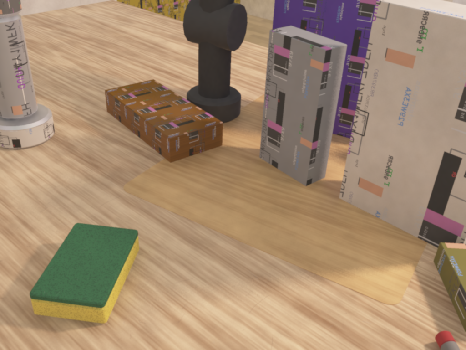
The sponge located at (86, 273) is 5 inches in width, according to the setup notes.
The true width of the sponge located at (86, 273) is 5 inches.
